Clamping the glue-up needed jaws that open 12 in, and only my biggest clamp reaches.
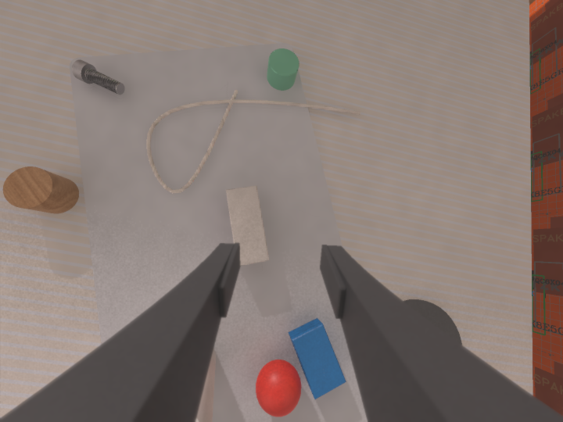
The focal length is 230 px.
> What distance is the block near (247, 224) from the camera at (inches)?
8.4 in.
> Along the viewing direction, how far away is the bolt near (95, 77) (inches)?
8.9 in.
